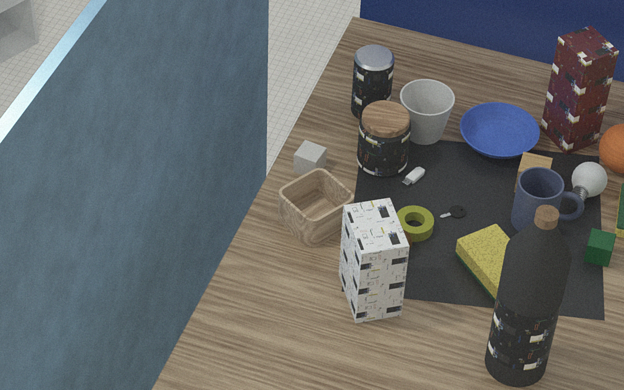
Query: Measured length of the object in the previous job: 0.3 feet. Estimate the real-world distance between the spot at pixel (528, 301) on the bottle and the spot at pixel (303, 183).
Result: 1.6 feet
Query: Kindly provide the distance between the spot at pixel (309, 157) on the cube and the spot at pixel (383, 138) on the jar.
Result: 0.4 feet
